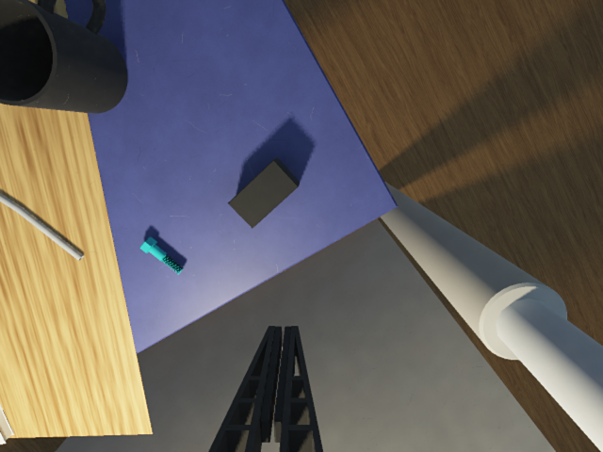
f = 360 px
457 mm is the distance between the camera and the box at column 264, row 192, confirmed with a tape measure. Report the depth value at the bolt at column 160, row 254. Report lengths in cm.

51.7

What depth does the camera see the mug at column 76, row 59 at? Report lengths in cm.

37.1

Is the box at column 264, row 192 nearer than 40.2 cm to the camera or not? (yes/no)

no

